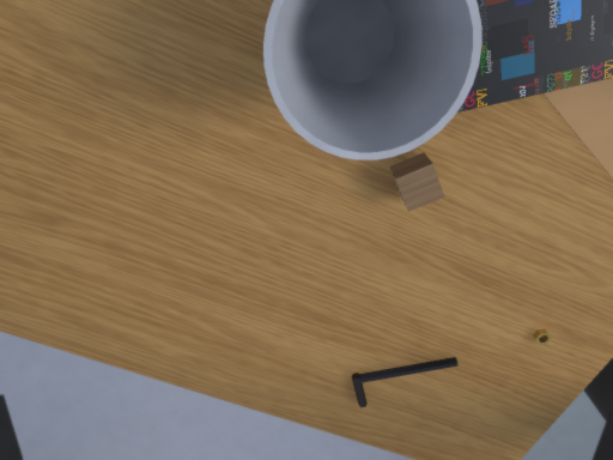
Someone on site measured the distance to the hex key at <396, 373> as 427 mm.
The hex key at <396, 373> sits 427 mm from the camera.
